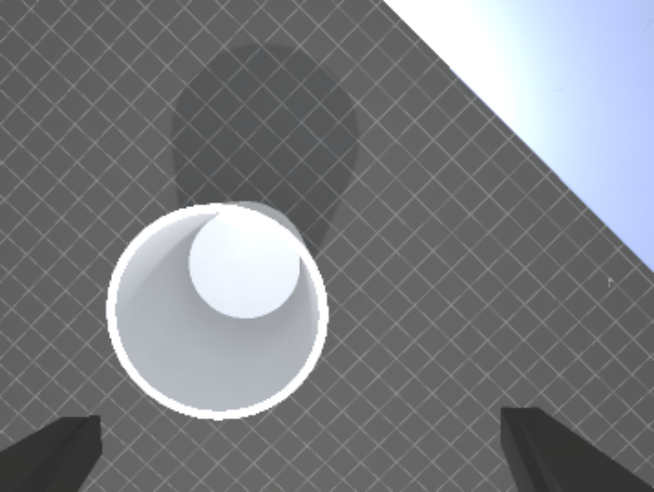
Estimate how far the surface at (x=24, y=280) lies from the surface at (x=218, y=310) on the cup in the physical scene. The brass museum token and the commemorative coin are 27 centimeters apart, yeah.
8.7 centimeters.
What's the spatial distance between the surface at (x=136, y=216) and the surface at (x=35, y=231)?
4.5 centimeters.
